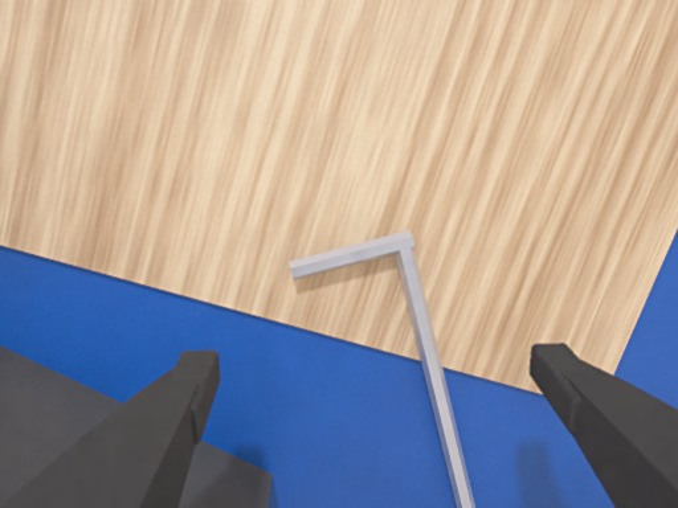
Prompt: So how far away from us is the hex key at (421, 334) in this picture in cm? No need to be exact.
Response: 14 cm.

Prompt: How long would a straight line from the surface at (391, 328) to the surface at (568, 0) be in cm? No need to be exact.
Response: 8 cm.

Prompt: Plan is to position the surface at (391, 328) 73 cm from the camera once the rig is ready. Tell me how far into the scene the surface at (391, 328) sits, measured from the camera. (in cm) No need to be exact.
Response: 14 cm.

